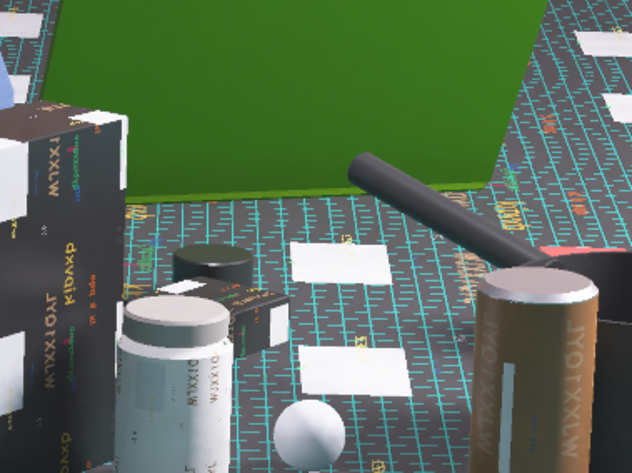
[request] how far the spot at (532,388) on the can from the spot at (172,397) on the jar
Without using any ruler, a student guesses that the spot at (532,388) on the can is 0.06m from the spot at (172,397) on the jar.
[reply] Approximately 0.19m
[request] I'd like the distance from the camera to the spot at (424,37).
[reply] Approximately 2.83m
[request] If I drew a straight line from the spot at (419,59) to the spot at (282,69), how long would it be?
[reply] Approximately 0.1m
